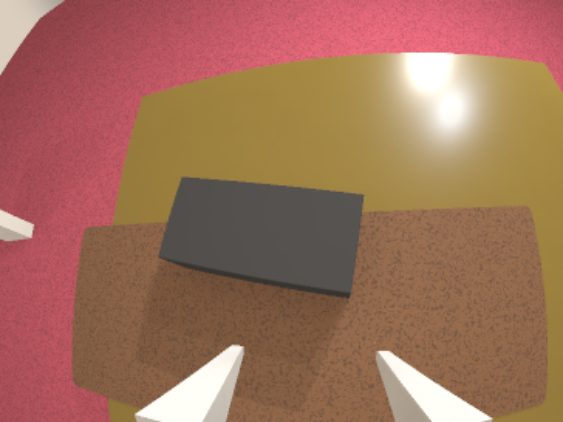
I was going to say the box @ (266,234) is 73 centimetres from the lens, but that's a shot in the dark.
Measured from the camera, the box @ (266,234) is 26 centimetres away.
